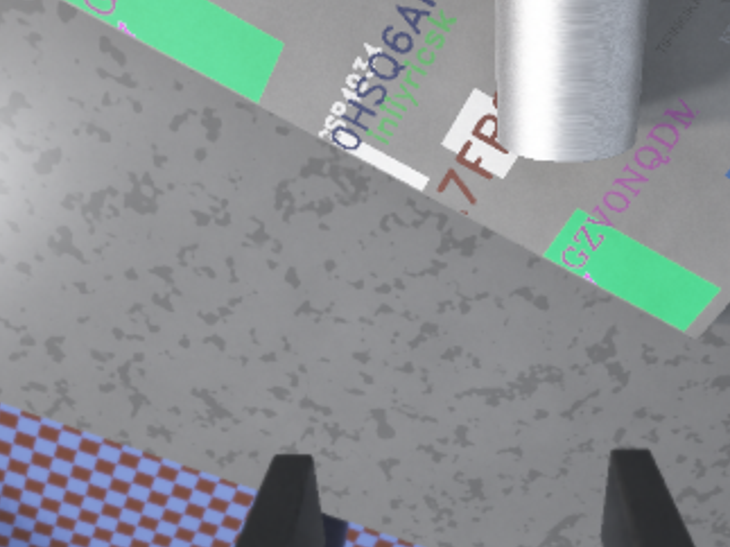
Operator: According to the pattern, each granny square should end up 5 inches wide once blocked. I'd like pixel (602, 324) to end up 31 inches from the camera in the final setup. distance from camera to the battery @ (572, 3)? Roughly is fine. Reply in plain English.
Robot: Its depth is about 5 inches.
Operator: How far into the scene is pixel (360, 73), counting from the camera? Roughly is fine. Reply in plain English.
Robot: Depth: 7 inches.
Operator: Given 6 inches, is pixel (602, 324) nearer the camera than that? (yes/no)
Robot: no
